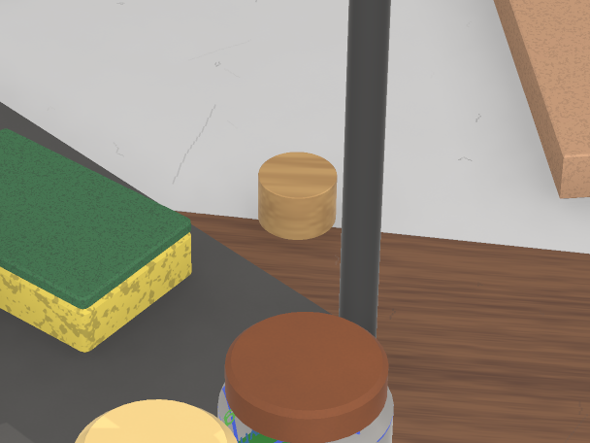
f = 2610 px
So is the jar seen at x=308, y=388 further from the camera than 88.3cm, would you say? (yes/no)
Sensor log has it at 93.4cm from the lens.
yes
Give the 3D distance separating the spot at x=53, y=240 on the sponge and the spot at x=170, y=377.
I get 8cm.
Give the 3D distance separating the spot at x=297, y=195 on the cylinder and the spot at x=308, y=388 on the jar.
25.9cm
